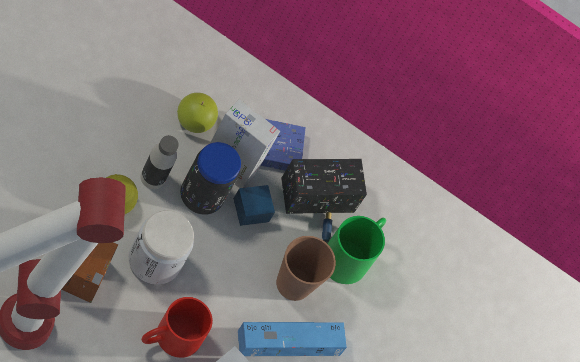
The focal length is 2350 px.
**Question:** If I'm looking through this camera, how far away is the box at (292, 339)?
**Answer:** 3.77 metres

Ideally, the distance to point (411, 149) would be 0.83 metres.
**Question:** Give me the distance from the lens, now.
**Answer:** 4.3 metres

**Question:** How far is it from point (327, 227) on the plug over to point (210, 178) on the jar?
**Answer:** 0.25 metres

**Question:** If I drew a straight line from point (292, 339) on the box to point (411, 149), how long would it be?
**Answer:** 0.65 metres

